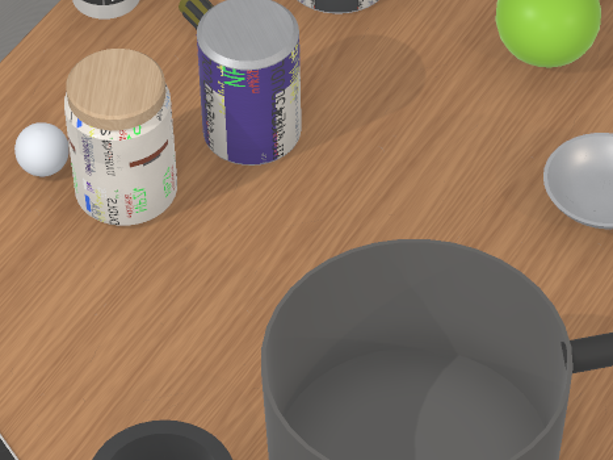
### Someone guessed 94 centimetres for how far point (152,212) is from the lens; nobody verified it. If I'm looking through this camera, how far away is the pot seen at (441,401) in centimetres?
169 centimetres

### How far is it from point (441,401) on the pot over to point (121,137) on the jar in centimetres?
29 centimetres

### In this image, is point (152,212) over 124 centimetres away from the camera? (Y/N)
Y

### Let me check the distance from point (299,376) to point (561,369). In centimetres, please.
19 centimetres

